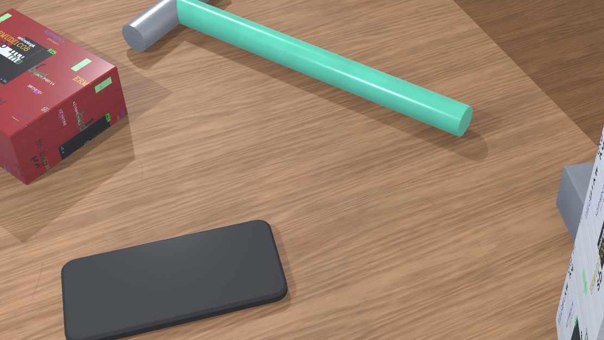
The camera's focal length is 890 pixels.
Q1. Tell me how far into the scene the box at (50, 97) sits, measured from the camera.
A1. ~65.2 cm

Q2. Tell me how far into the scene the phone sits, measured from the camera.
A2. ~57.8 cm

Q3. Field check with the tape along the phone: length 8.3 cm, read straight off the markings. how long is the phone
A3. 8.3 cm

